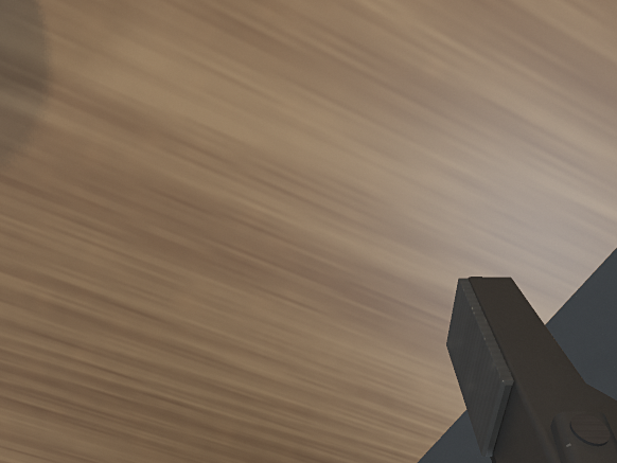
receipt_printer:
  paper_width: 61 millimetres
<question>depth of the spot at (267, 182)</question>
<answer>~185 millimetres.</answer>
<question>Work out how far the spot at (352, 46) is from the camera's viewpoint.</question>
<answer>~161 millimetres.</answer>
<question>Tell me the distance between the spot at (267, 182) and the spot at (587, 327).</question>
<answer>~1176 millimetres.</answer>
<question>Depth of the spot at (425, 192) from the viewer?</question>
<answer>~186 millimetres.</answer>
